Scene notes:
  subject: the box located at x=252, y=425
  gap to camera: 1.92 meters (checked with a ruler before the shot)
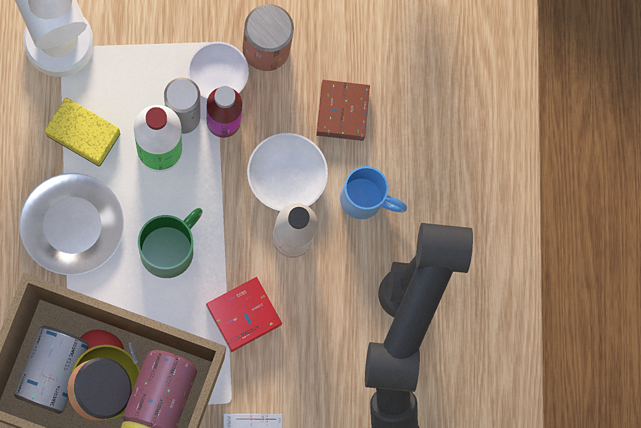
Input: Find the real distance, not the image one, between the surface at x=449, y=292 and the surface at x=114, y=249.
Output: About 0.43 meters
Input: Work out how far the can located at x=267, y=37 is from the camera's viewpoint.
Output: About 1.98 meters
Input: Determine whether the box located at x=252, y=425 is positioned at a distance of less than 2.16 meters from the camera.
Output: Yes
